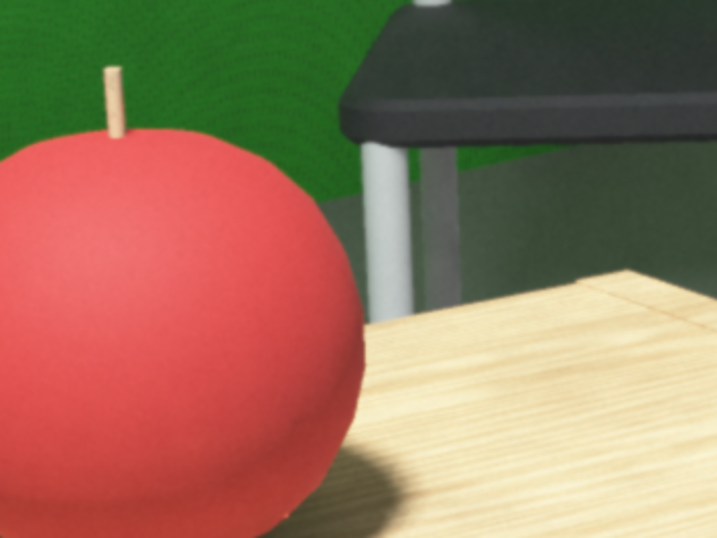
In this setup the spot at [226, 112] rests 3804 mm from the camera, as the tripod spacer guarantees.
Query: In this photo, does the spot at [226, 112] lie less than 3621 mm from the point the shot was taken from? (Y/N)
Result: N
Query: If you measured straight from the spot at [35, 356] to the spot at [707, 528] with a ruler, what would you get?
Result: 131 mm
